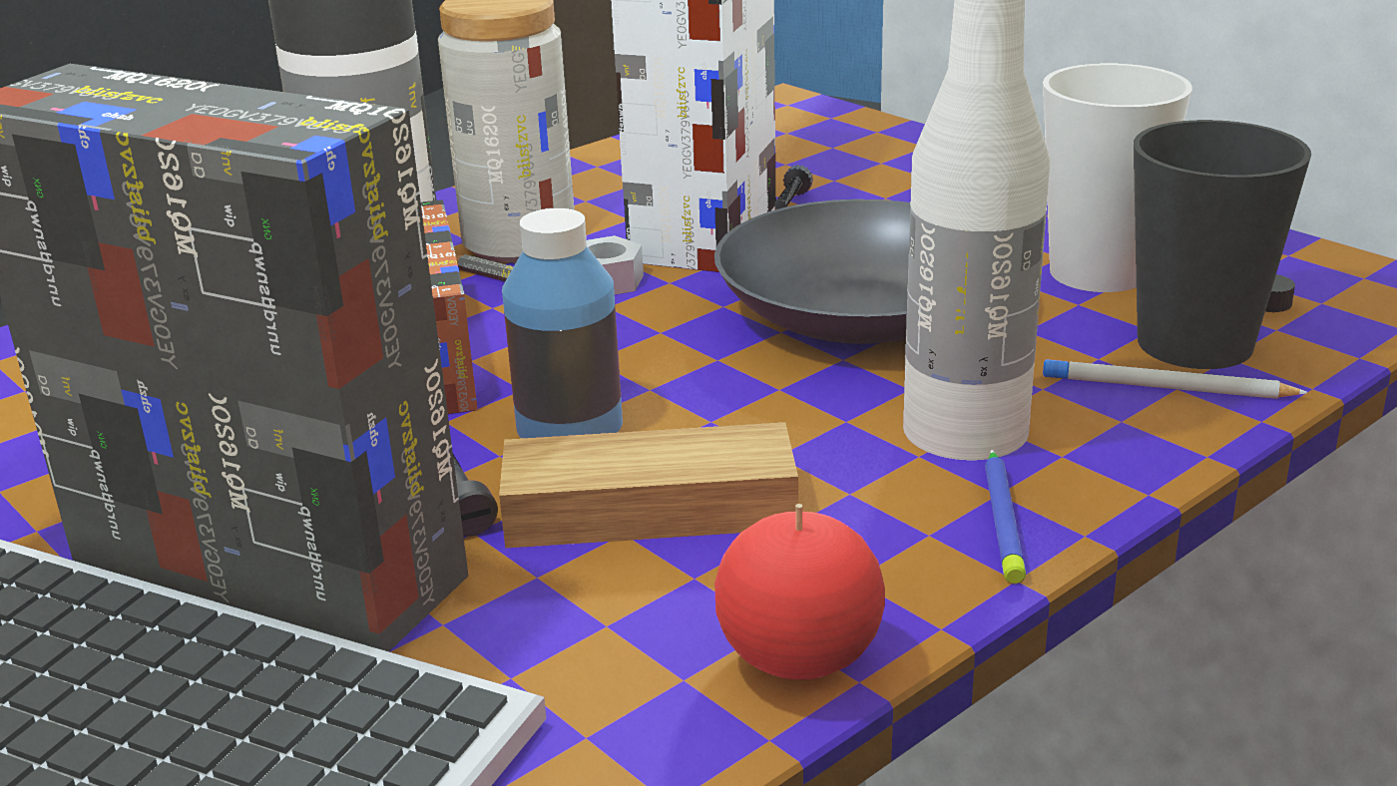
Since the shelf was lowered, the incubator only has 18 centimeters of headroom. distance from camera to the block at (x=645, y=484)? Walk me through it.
Real size ≈ 12.8 cm
Edge pixels: (499, 494), (797, 475)
Apparent size = √((797 - 499)² + (494 - 475)²) = 299 px
Focal length ≈ 1540 px
Depth = focal length · real size / apparent size = 1540 · 12.8 / 299 = 65.9 cm
